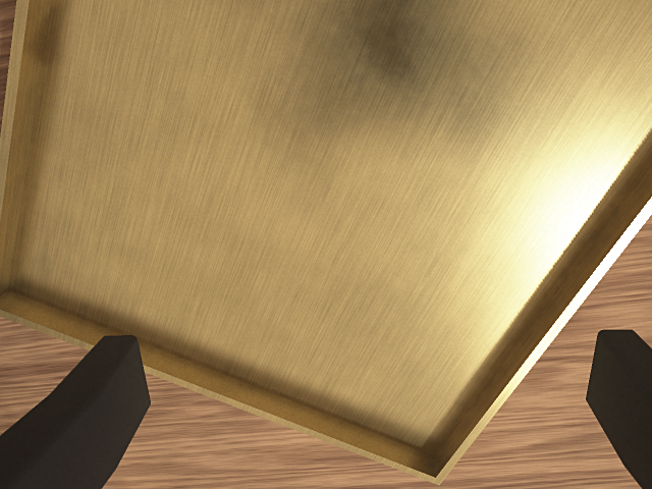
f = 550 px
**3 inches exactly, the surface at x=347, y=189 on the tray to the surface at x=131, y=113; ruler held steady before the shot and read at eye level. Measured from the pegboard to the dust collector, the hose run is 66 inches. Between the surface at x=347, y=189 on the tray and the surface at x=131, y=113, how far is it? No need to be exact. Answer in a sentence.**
The surface at x=347, y=189 on the tray and the surface at x=131, y=113 are 3 inches apart.

